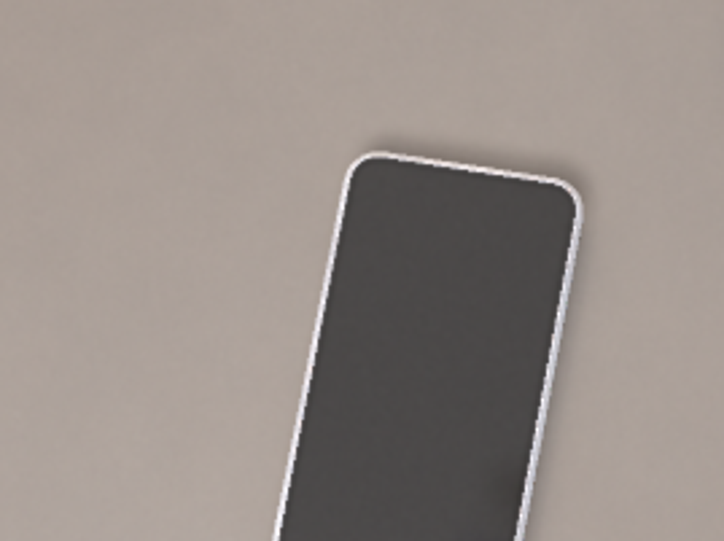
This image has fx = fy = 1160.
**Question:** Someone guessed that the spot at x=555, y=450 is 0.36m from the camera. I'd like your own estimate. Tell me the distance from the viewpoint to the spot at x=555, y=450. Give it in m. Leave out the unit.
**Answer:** 0.326

